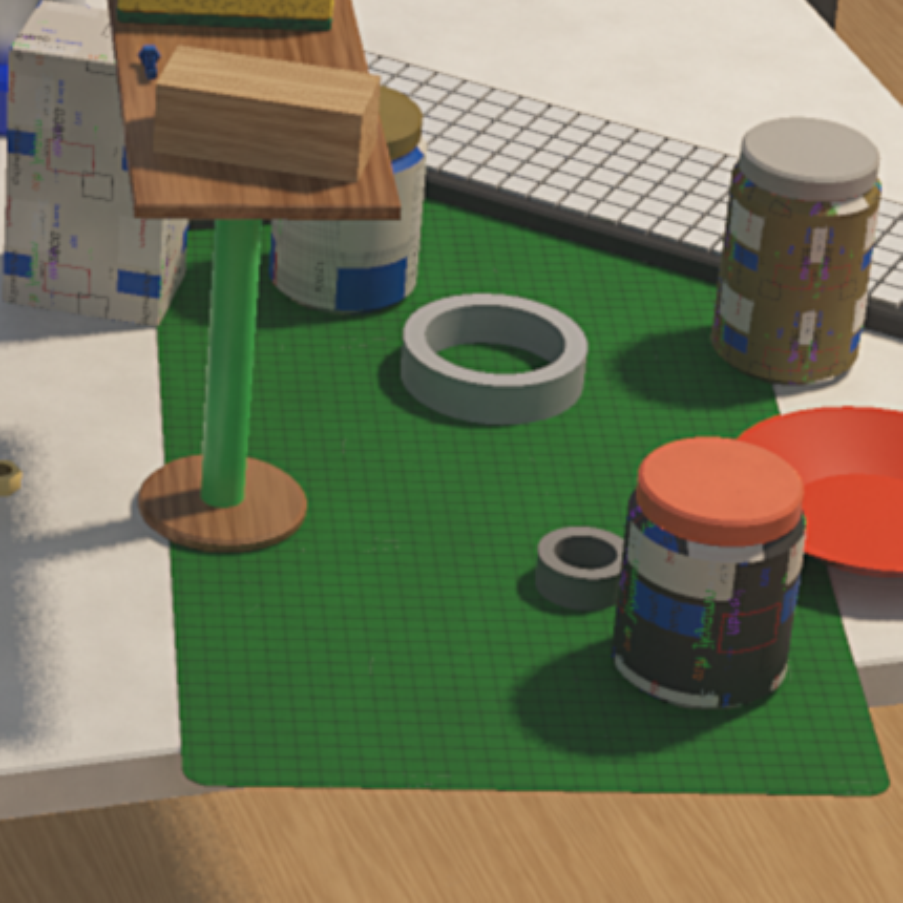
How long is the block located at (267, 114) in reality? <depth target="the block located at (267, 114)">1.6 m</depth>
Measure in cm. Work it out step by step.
Distance: about 160.0 cm, as given
Edges: (156, 97), (376, 130)
Span in the image = sqrt((376 - 156)^2 + (130 - 97)^2) = 222 px
Focal length: about 4370 px
Actual span = distance * span in the image / focal length = 160.0 * 222 / 4370 = 8.1 cm
